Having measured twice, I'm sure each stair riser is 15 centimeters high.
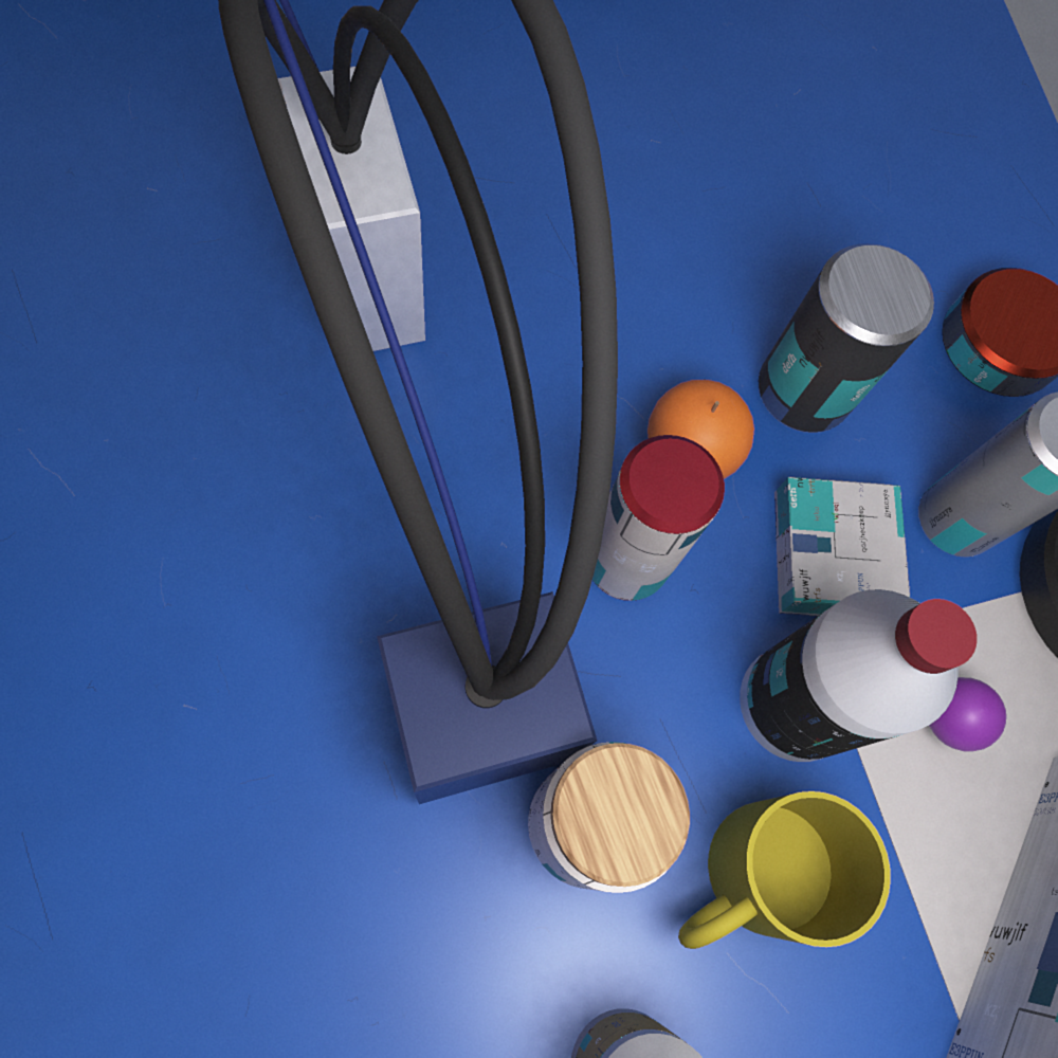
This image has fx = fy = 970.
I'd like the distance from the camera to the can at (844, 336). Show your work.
Physical size ~ 6.4 cm
Edges: (802, 302), (883, 374)
Size in the image = sqrt((883 - 802)**2 + (374 - 302)**2) = 108 px
Distance = focal length * physical size / size in the image = 970 * 6.4 / 108 = 57.5 cm
